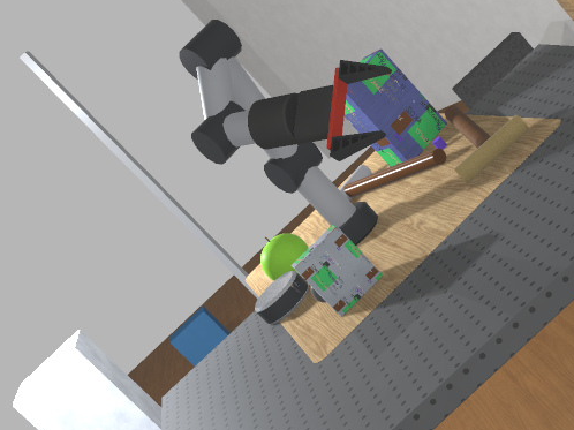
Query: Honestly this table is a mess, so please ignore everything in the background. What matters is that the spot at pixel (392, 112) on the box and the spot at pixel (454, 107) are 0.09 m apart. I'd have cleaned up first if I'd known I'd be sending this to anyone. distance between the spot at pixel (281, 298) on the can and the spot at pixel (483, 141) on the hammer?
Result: ~0.34 m
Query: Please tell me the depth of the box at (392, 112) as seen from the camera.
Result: ~1.58 m
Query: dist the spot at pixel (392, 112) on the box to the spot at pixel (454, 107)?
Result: 0.09 m
